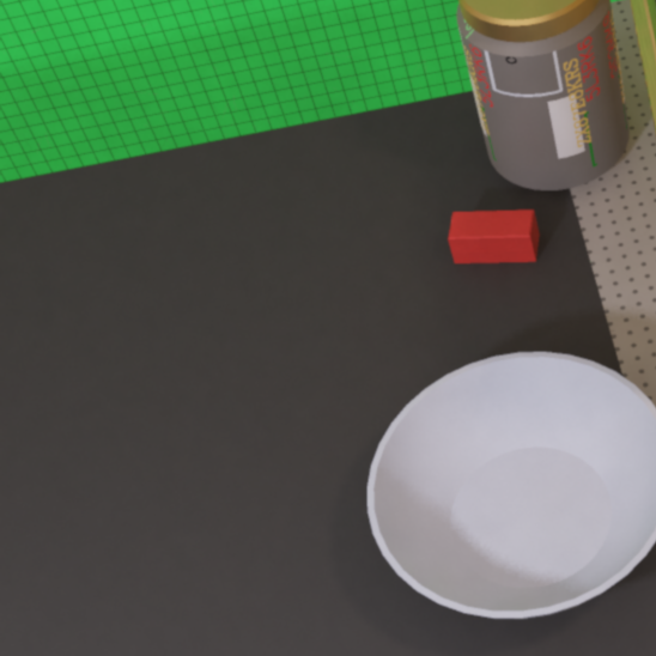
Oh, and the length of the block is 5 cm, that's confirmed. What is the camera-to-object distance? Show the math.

Real span ≈ 5.0 cm, as given
Edges: (449, 237), (538, 235)
Span in pixels = √((538 - 449)² + (237 - 235)²) = 89 px
Focal length ≈ 1580 px
Depth = focal length · real span / span in pixels = 1580 · 5.0 / 89 = 88.8 cm
